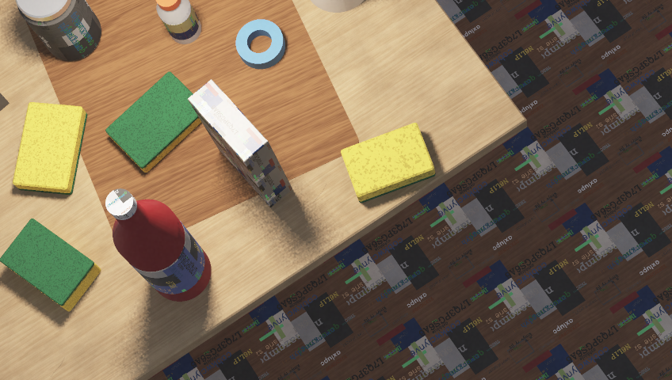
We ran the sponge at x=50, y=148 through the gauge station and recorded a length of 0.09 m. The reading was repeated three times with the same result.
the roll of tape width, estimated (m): 0.05
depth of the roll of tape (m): 1.6
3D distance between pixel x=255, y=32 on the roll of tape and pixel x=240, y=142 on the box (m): 0.21
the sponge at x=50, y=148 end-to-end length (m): 0.09
